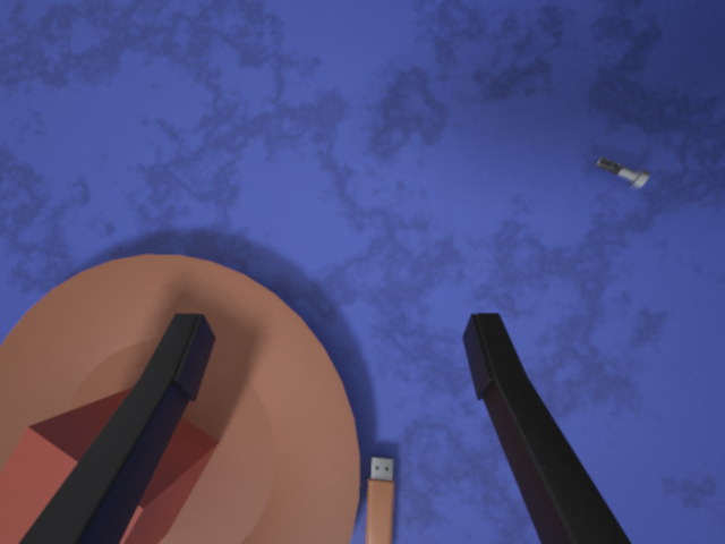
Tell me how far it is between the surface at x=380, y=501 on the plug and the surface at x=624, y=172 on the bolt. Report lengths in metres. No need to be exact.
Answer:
0.22 meters
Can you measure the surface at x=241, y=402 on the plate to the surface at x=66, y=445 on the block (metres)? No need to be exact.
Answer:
0.08 meters
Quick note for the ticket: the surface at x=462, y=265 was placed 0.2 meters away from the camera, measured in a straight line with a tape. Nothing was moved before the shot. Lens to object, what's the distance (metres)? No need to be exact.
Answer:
0.2 meters
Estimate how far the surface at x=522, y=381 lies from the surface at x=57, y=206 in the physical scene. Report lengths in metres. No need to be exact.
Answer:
0.28 meters
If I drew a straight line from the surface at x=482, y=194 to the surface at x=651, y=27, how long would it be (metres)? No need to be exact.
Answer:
0.13 meters
